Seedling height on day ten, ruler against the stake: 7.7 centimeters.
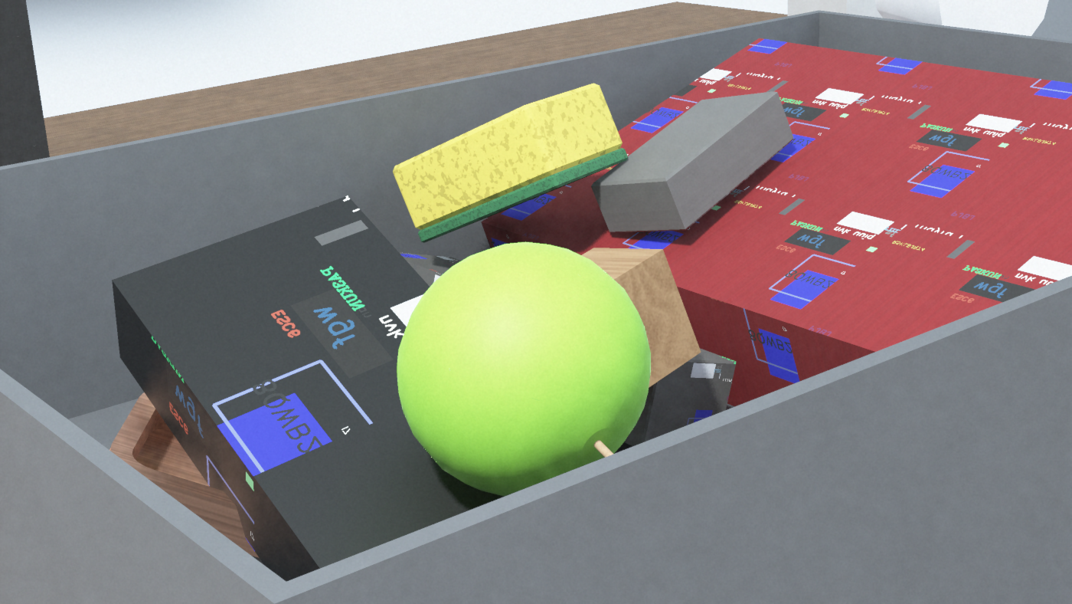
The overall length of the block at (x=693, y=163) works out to 10 centimeters.
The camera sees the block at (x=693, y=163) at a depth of 67.2 centimeters.
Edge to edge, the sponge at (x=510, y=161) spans 3.8 centimeters.
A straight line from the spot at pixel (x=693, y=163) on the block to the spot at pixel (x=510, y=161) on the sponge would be 8 centimeters long.
